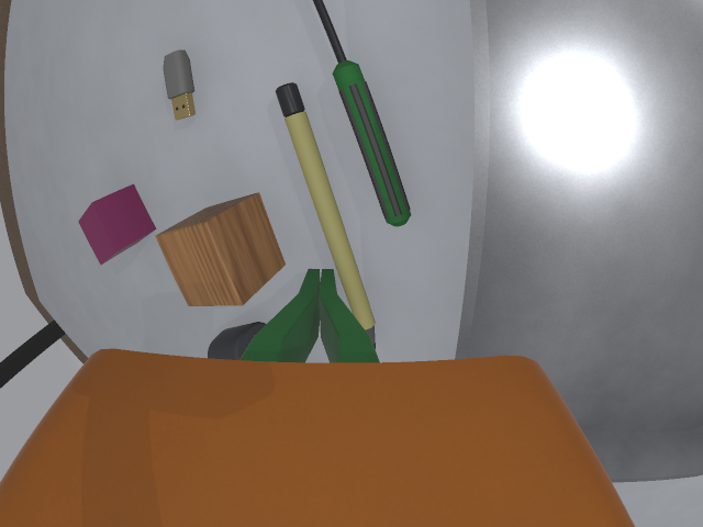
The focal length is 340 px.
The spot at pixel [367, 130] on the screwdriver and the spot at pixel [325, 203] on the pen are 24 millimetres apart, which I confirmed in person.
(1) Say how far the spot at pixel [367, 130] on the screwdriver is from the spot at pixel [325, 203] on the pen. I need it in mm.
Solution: 24
